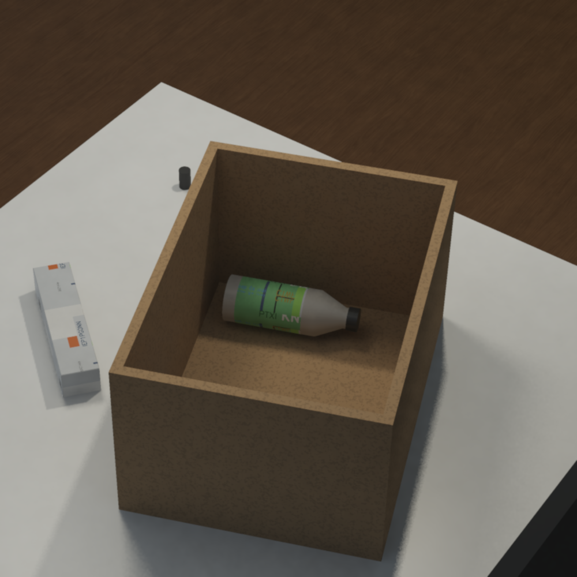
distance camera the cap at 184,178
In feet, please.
7.8 feet
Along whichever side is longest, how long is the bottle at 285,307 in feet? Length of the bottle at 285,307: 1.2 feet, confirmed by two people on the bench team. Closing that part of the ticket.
1.2 feet
